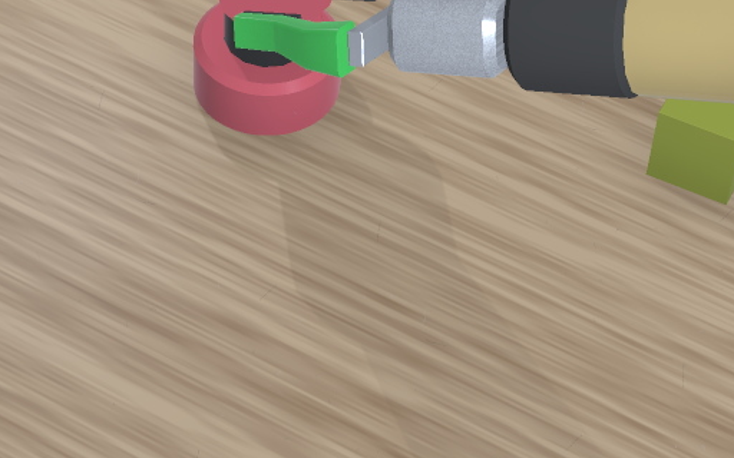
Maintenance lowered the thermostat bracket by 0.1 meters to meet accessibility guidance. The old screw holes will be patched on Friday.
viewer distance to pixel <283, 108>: 1.15 meters.
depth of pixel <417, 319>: 1.1 meters.
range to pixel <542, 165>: 1.17 meters.
